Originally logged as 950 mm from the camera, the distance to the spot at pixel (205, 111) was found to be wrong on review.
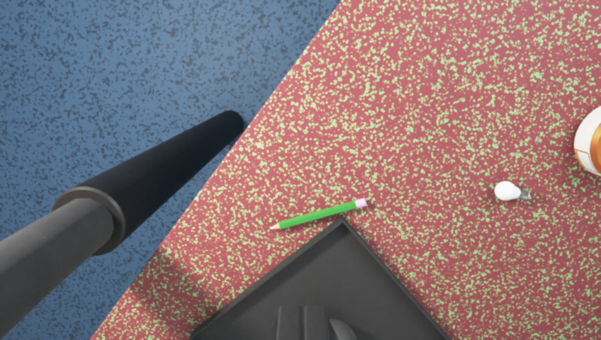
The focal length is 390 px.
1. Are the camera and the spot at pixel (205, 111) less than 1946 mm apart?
Yep
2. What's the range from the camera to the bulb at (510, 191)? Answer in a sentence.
The scene depth at the bulb at (510, 191) is 436 mm.
